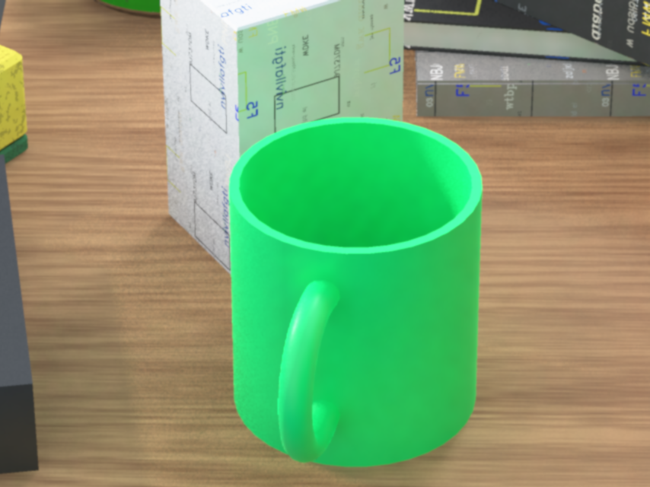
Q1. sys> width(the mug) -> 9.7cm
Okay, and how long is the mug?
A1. The longest visible dimension of the mug is 14.1cm.

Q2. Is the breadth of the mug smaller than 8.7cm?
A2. Nope.

